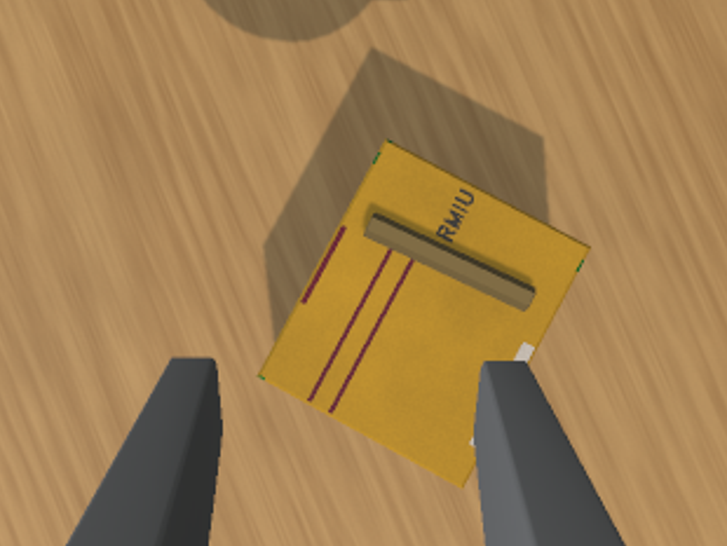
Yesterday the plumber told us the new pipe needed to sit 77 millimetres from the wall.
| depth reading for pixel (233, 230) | 270 millimetres |
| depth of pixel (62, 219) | 270 millimetres |
